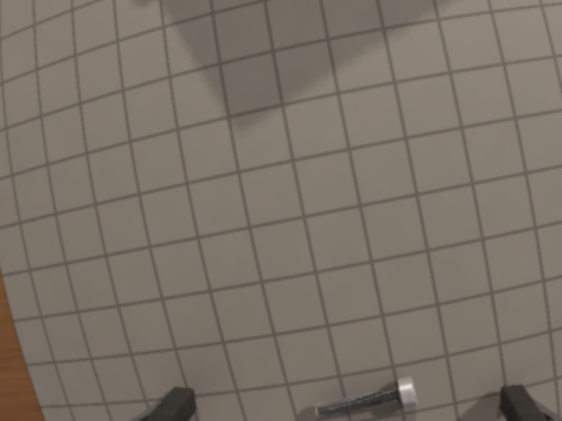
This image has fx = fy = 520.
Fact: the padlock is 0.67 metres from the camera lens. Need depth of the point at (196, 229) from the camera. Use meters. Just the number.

0.164

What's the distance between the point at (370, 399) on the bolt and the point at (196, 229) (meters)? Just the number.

0.076

